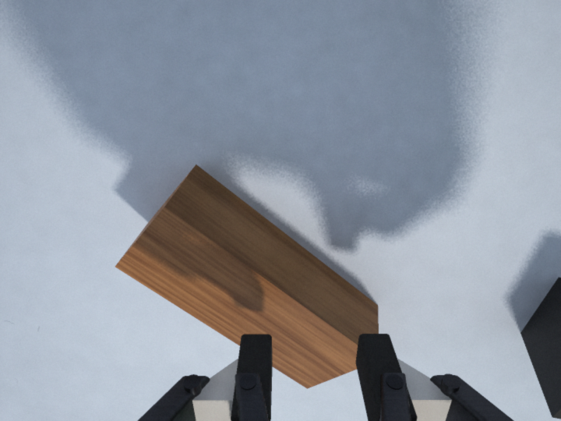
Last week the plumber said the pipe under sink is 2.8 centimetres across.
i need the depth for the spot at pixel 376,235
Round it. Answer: About 13 centimetres.
